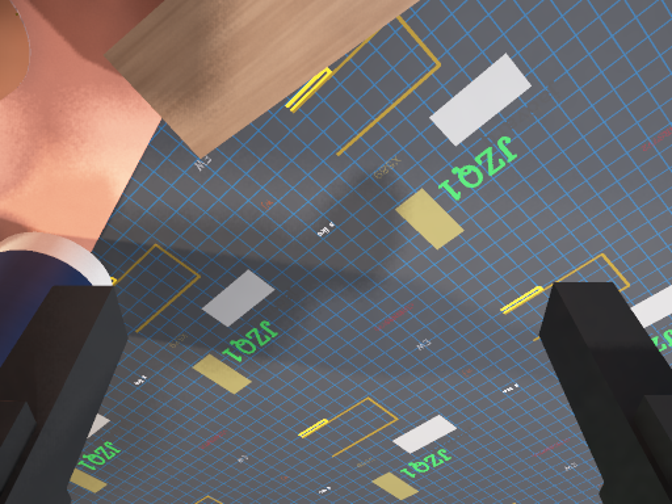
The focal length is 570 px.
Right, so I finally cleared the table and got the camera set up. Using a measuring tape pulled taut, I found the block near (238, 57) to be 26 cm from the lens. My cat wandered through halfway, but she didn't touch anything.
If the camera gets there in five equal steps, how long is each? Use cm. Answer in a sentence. That would be 5.2 cm.
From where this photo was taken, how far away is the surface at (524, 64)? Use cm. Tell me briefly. 30.9 cm from the camera.
